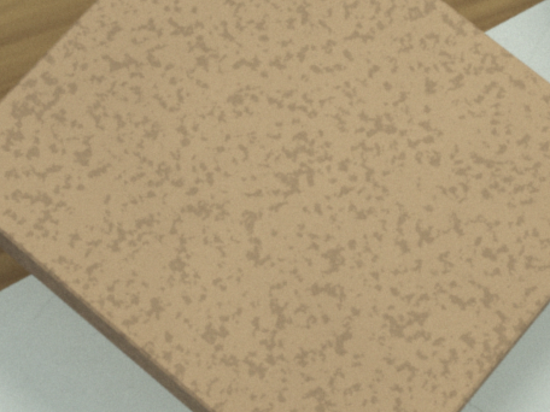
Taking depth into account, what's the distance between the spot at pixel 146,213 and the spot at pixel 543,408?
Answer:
0.109 m
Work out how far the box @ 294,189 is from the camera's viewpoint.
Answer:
0.378 m
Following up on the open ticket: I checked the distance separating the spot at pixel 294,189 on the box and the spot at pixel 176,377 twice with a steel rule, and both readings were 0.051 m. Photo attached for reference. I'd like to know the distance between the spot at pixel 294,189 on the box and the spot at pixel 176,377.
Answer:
0.051 m
